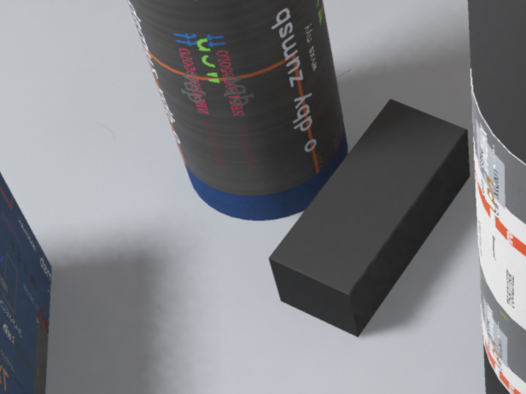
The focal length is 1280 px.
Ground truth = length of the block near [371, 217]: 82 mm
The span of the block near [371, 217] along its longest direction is 82 mm.
